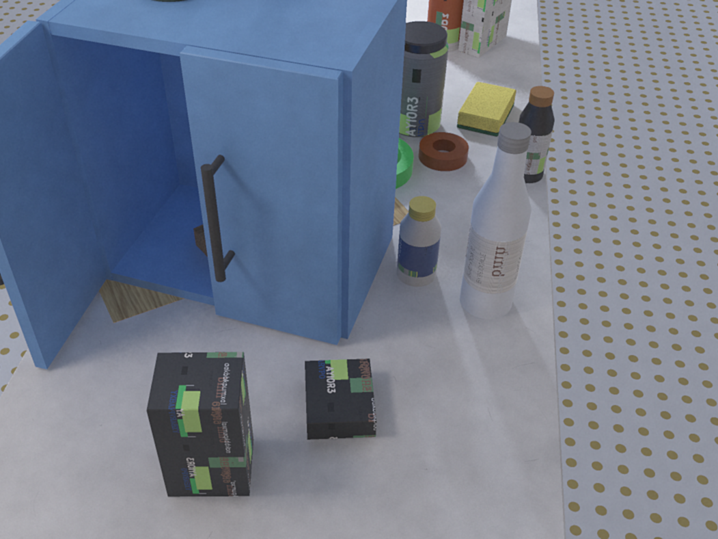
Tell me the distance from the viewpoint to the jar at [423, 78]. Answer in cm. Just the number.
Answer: 113.7
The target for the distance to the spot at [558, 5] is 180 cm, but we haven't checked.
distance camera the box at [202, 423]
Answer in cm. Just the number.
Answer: 68.9
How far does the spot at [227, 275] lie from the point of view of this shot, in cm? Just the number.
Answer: 88.3
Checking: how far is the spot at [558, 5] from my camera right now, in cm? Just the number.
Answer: 338
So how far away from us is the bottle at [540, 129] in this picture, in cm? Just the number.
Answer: 107.3
